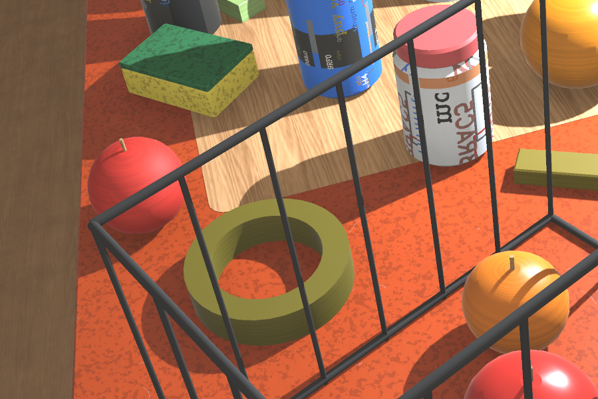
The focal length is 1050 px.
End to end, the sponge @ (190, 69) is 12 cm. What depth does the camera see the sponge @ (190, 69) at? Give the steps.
Real size: about 12.0 cm (as stated)
Edge pixels: (128, 54), (249, 84)
Apparent size = sqrt((249 - 128)^2 + (84 - 54)^2) = 125 px
Distance from the camera = focal length * real size / apparent size = 1050 * 12.0 / 125 = 100.8 cm
